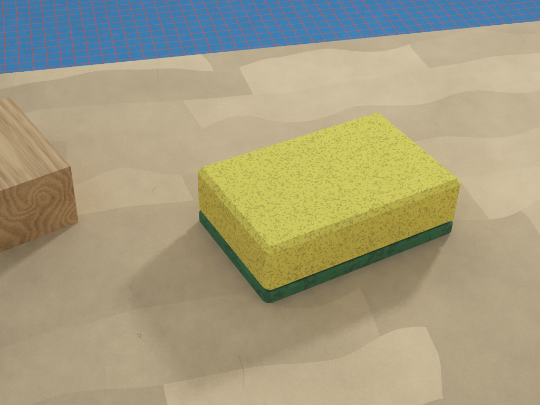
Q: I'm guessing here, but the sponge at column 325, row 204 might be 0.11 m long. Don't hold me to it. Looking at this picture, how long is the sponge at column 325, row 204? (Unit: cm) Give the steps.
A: Distance ≈ 37.3 cm
Opposite edges: (216, 243), (432, 158)
Span in the image = √((432 − 216)² + (243 − 158)²) = 232 px
Focal length ≈ 910 px
Physical span = distance × span in the image / focal length = 37.3 × 232 / 910 = 9.5 cm
